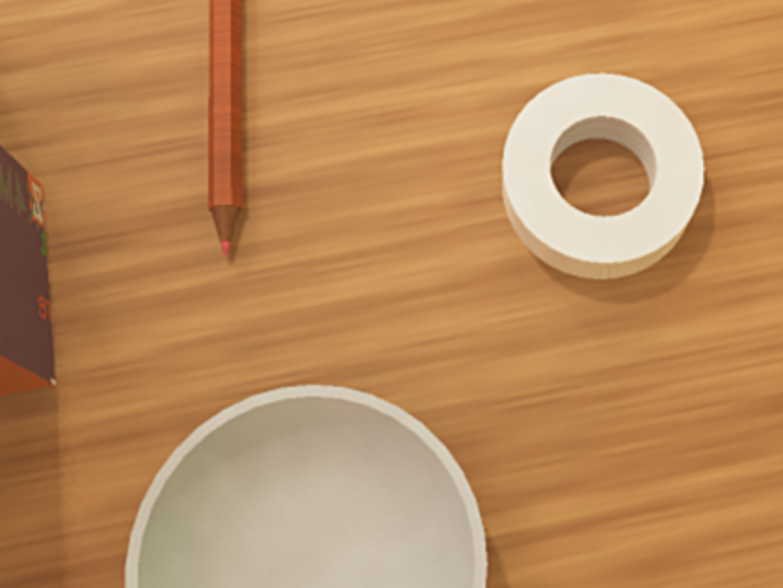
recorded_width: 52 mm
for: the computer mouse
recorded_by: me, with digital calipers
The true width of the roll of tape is 59 mm.
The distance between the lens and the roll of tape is 384 mm.
